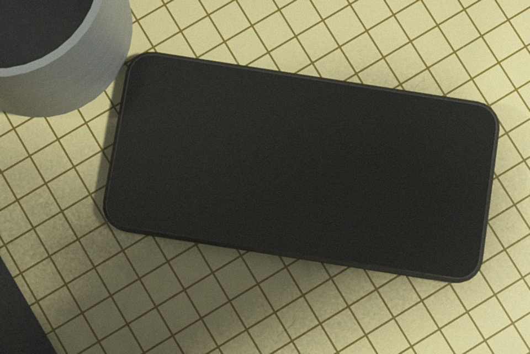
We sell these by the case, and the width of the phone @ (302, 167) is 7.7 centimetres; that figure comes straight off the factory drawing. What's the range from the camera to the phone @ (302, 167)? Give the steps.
Real span = 7.7 cm (your figure)
Edges: (288, 257), (316, 76)
Apparent span = √((316 − 288)² + (257 − 76)²) = 183 px
Focal length ≈ 1090 px
Depth = focal length × real span ÷ apparent span = 1090 × 7.7 ÷ 183 = 45.9 cm
